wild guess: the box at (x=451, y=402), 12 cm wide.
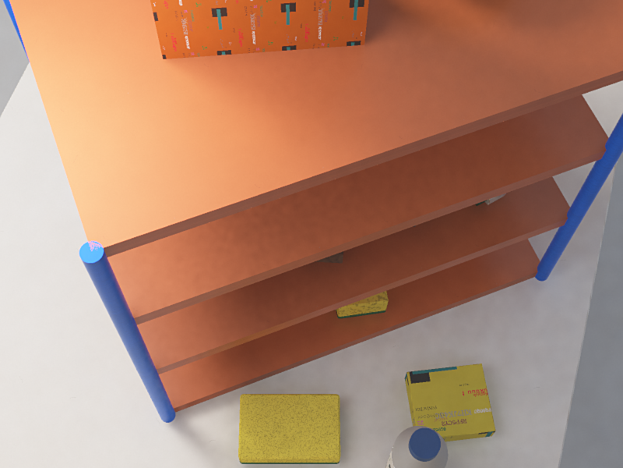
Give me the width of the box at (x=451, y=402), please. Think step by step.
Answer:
Distance ≈ 104.3 cm
Endpoints: (410, 408), (488, 399)
Apparent size = √((488 - 410)² + (408 - 399)²) = 79 px
Focal length ≈ 950 px
Actual size = distance · apparent size / focal length = 104.3 · 79 / 950 = 8.7 cm
